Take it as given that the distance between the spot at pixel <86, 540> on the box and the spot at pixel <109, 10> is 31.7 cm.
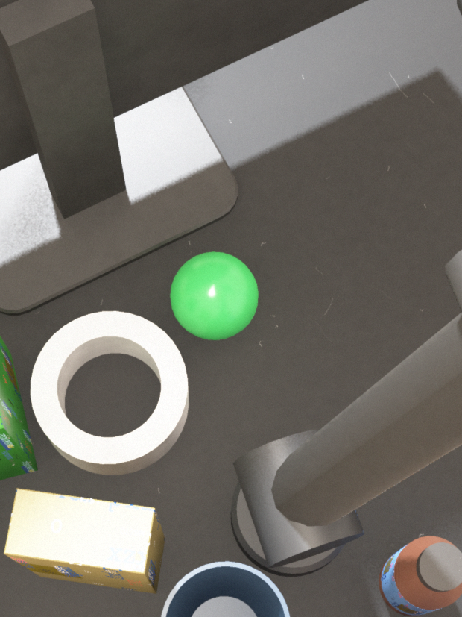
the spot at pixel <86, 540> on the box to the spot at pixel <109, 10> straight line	31.7 cm
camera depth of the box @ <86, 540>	69.4 cm
